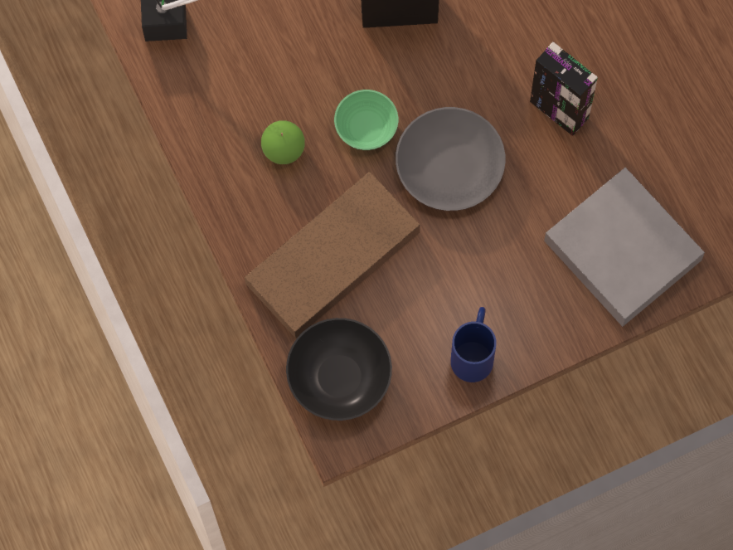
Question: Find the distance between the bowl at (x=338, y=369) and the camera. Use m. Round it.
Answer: Around 3.9 m.

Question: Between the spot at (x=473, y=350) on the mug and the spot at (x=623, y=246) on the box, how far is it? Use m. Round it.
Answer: It comes to 0.3 m.

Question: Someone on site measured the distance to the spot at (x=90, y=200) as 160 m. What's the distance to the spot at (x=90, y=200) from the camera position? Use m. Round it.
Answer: Roughly 4.8 m. The 160 m figure must have the wrong number or unit.

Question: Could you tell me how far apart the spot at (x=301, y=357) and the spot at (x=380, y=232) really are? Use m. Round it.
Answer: Roughly 0.2 m in a straight line.

